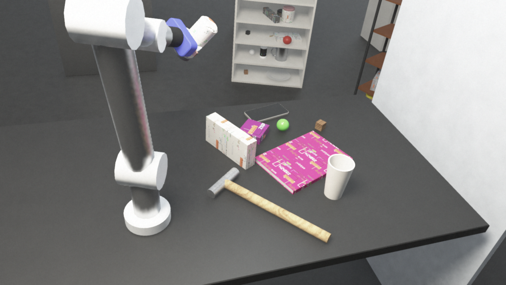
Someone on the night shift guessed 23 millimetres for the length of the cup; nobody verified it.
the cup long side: 120 millimetres.
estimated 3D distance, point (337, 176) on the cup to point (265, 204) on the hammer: 196 millimetres.
